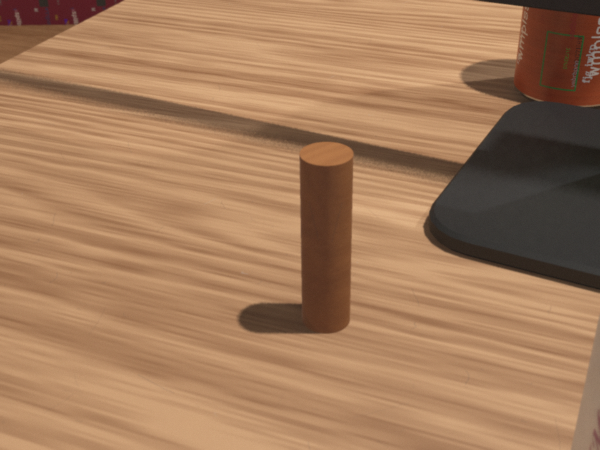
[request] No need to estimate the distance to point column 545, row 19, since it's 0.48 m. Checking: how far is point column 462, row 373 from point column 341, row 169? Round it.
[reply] 0.09 m
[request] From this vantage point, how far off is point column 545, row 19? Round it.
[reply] 0.48 m
